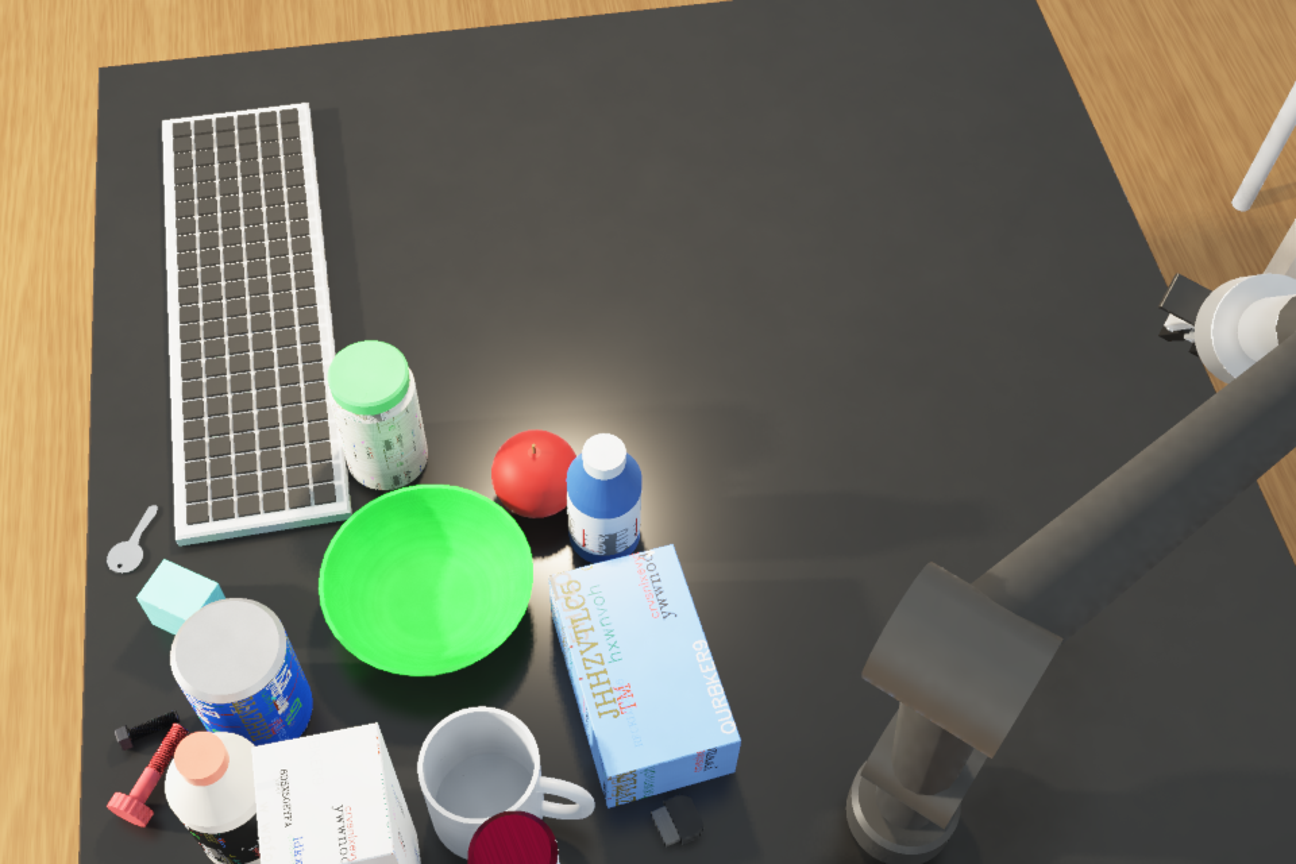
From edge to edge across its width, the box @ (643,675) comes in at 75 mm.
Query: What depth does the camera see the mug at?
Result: It's 805 mm away.
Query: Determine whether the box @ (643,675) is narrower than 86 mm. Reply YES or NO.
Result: YES
